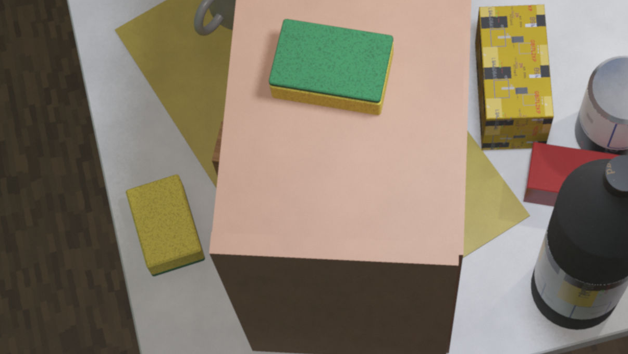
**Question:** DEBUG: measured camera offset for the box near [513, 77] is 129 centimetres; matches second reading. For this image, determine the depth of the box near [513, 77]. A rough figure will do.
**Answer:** Depth: 129 centimetres.

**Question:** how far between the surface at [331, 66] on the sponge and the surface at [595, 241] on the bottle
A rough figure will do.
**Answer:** Straight line: 26 centimetres.

